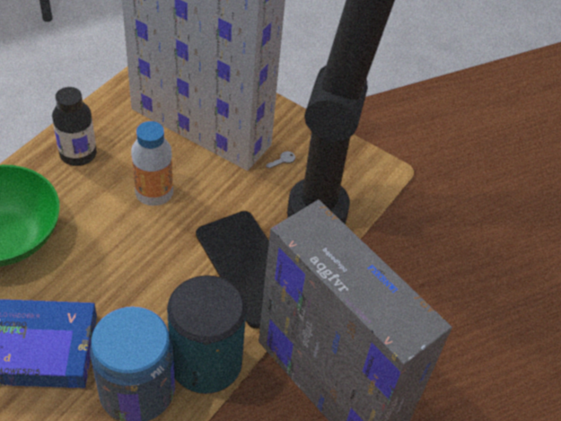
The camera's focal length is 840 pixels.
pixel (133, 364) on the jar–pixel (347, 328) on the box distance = 0.194 m
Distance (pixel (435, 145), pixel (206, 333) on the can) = 0.469 m
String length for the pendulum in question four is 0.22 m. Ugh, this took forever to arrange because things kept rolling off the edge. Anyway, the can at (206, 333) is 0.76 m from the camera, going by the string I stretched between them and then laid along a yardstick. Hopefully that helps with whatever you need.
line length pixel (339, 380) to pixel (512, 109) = 0.546 m
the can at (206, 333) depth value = 0.76 m
